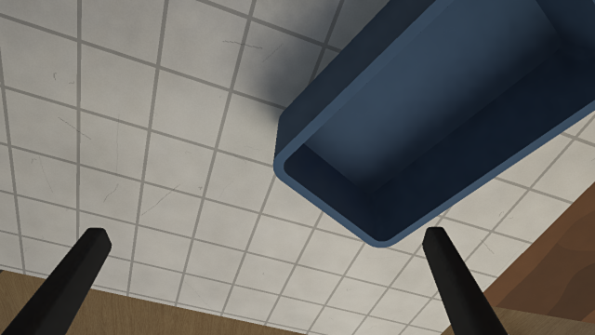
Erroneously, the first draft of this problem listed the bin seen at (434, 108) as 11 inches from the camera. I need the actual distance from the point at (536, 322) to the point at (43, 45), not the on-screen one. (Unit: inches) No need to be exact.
Approx. 94 inches
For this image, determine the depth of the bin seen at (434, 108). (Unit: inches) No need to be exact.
Approx. 8 inches
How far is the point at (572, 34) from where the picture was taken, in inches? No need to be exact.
Approx. 7 inches
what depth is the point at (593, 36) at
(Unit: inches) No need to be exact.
Approx. 6 inches
